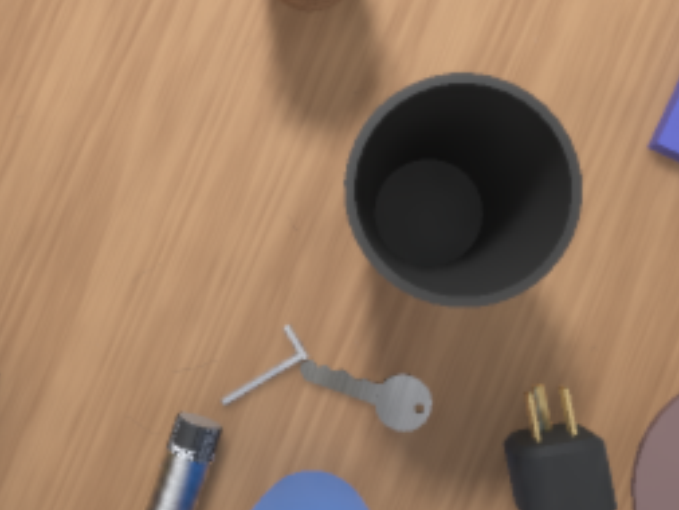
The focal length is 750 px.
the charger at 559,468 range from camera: 26 cm
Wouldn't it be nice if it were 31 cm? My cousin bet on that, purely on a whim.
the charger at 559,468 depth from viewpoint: 26 cm
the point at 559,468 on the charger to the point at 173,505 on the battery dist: 14 cm
